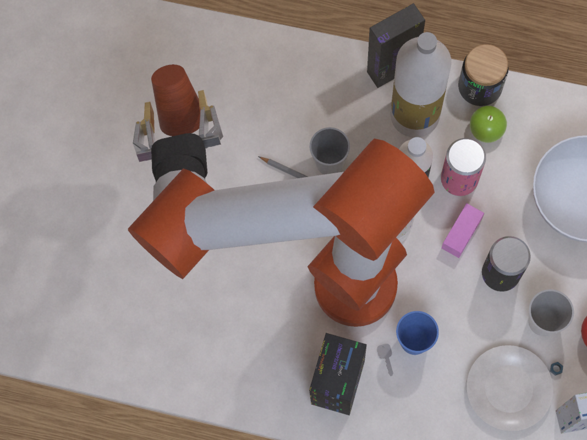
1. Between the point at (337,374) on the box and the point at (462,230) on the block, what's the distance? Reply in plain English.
From the point at (337,374) on the box to the point at (462,230) on the block it is 0.36 metres.
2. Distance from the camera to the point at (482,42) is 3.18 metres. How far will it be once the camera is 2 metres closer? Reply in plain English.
That comes to 1.18 metres.
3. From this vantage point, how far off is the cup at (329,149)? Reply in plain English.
The depth at the cup at (329,149) is 2.2 metres.
